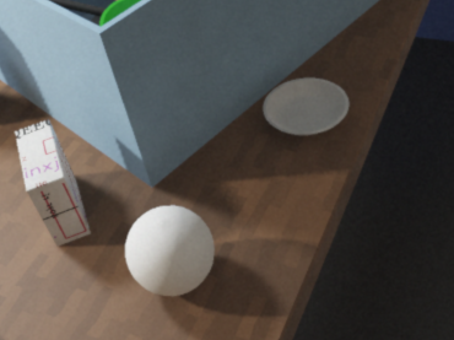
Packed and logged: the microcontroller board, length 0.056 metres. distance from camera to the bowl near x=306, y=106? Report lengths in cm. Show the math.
True size: about 7.7 cm
Edge pixels: (264, 106), (347, 106)
Apparent size = 347 - 264 = 83 px
Focal length: about 630 px
Distance = focal length * true size / apparent size = 630 * 7.7 / 83 = 58.4 cm
